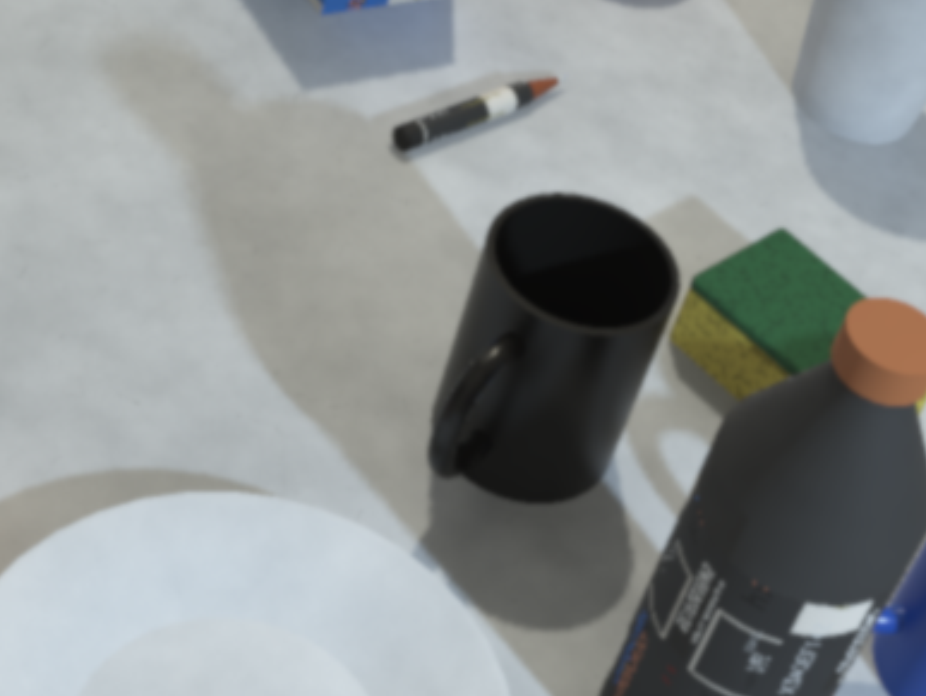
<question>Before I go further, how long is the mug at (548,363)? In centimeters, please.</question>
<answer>Approx. 11.4cm</answer>
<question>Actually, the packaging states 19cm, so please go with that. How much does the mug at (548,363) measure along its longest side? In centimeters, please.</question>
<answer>19cm</answer>
